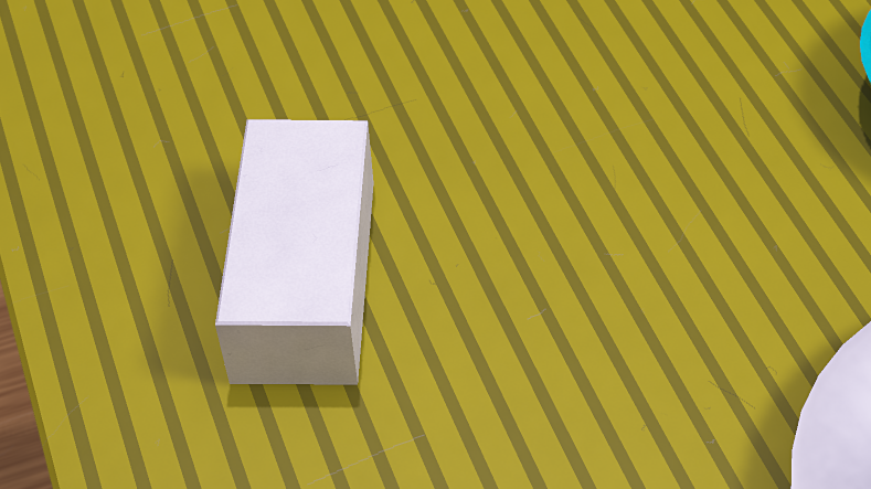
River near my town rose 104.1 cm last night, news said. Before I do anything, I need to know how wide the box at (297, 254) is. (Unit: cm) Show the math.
Distance ≈ 42.6 cm
Opposite edges: (228, 246), (367, 257)
Size in pixels = √((367 − 228)² + (257 − 246)²) = 139 px
Focal length ≈ 1500 px
True size = distance × size in pixels / focal length = 42.6 × 139 / 1500 = 3.9 cm
